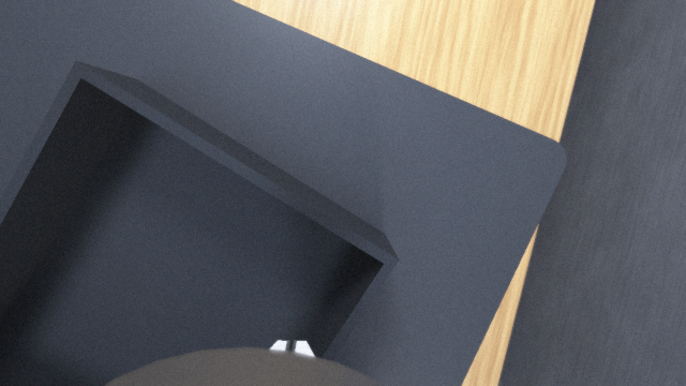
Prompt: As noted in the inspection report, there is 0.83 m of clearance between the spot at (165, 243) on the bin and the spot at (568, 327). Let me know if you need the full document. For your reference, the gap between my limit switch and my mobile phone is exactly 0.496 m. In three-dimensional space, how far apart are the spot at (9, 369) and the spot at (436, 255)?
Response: around 0.488 m

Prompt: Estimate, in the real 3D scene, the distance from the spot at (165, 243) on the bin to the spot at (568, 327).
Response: 0.83 m

